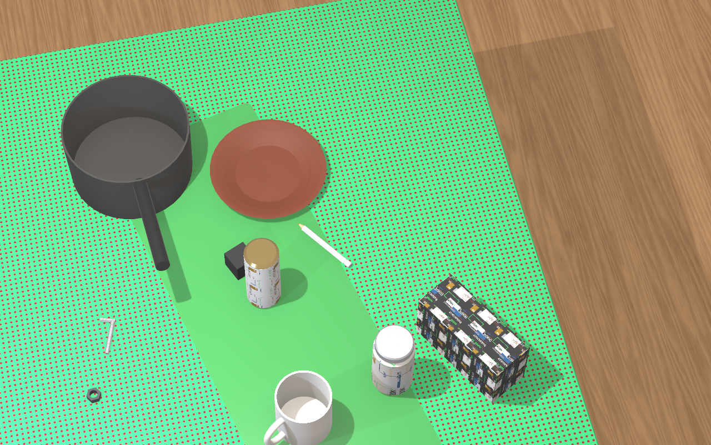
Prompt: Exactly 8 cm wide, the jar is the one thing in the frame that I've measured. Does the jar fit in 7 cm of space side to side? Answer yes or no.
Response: No

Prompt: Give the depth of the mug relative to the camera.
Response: That's 358 cm.

